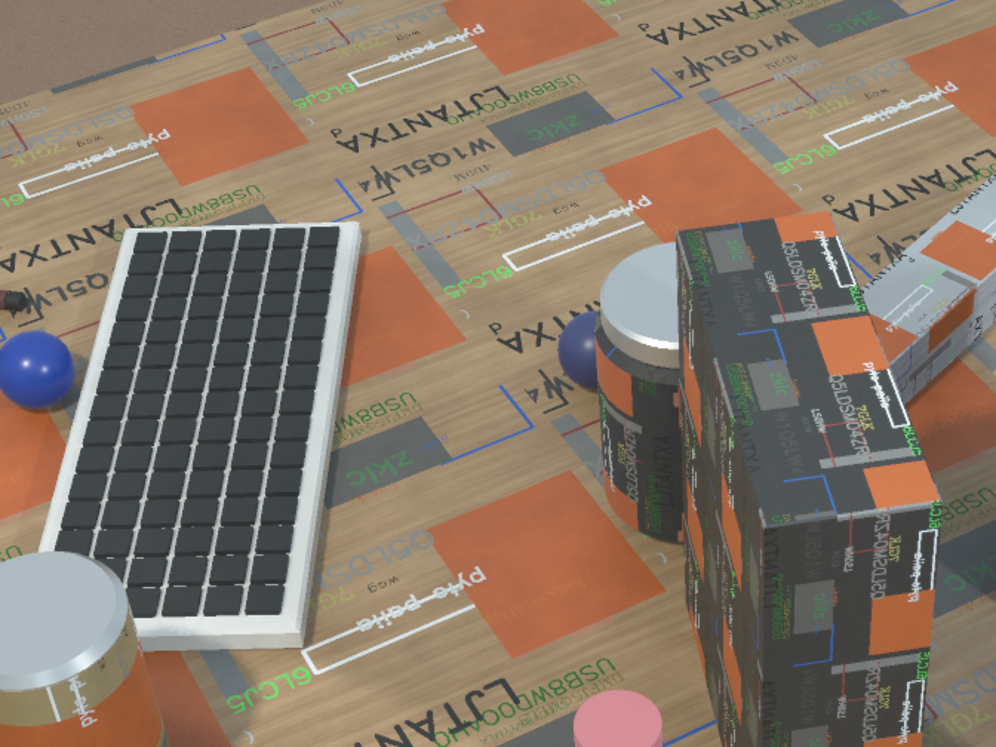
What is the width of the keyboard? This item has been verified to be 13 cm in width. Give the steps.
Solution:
Physical span = 13.0 cm (given)
So the width is 13.0 cm.
